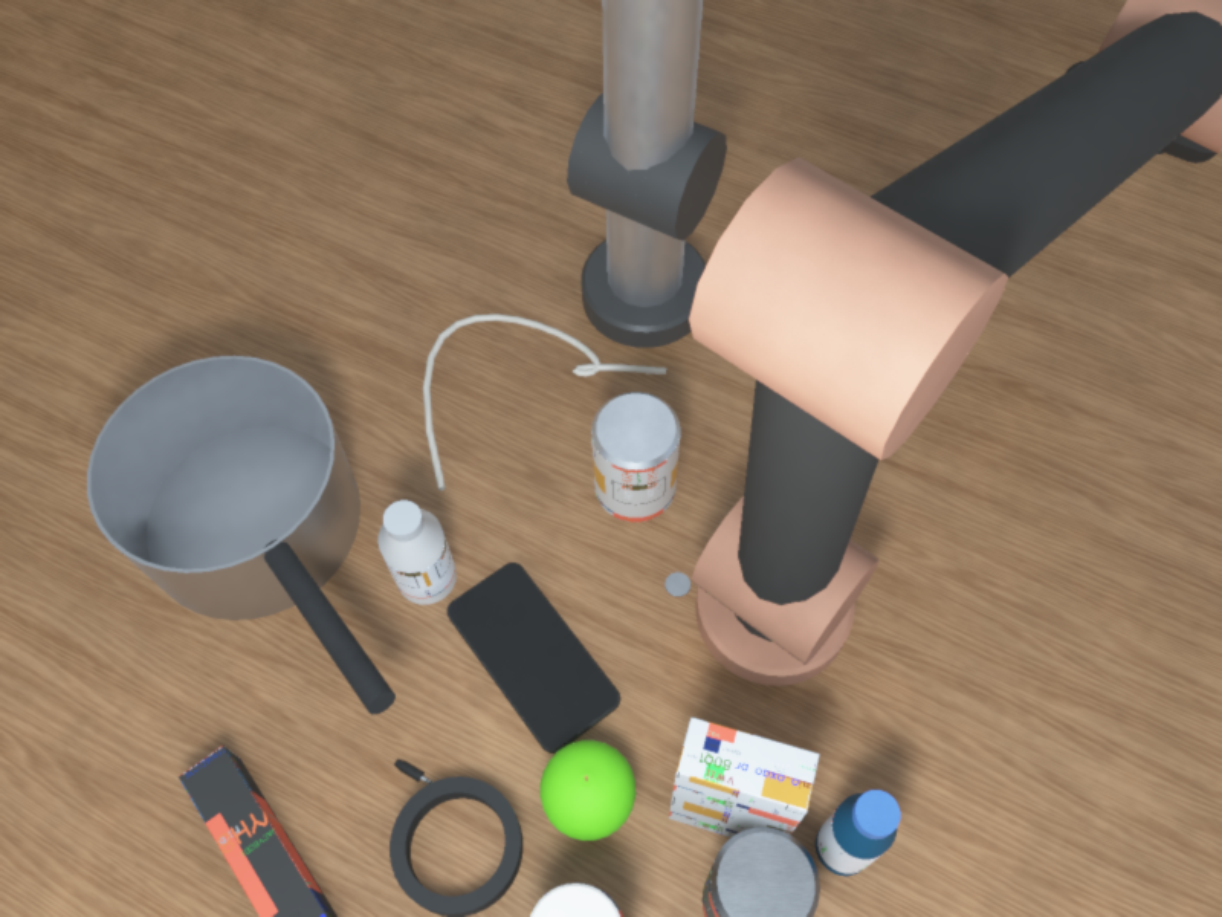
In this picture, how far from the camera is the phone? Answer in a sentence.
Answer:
The z-distance from the camera to the phone is 93.7 cm.
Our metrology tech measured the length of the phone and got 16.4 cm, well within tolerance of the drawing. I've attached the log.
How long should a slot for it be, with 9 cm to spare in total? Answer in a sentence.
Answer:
That would be 25.4 cm.
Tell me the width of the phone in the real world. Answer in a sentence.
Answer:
The width of the phone is 7.9 cm.
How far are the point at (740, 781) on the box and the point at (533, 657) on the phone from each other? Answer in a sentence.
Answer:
The 3D distance between the point at (740, 781) on the box and the point at (533, 657) on the phone comes to 26.6 cm.
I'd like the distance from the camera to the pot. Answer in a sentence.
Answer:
The pot has a depth from the camera of 105.9 cm.
